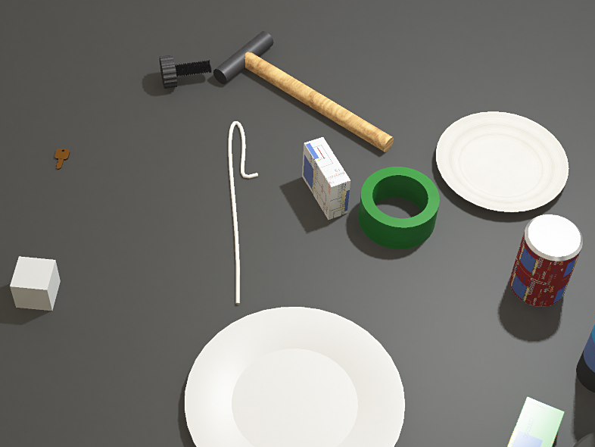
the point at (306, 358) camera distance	1.43 meters
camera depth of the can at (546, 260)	1.41 meters
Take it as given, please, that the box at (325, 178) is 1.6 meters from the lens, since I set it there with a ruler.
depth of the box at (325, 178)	1.6 meters
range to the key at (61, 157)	1.7 meters
